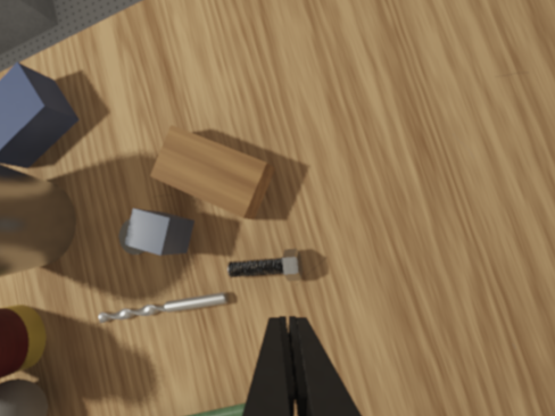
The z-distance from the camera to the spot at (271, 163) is 0.253 meters.
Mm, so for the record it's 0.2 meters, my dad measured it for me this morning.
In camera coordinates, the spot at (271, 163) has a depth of 0.2 meters.
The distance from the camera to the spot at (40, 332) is 0.22 meters.
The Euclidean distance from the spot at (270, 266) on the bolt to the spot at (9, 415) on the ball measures 0.146 meters.
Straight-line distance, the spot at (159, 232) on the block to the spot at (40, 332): 0.104 meters.
